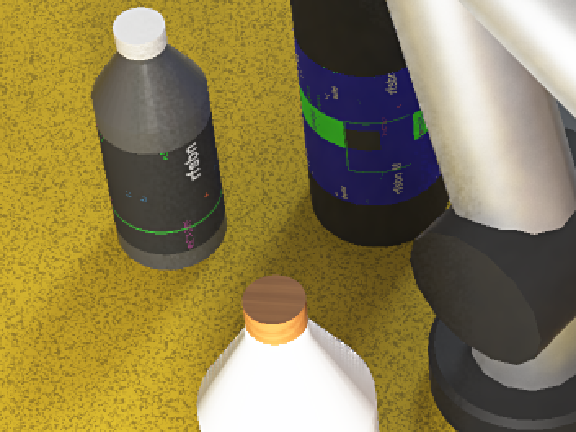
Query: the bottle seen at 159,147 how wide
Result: 0.07 m
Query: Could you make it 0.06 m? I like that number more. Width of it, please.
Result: 0.07 m
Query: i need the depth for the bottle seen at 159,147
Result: 1.61 m
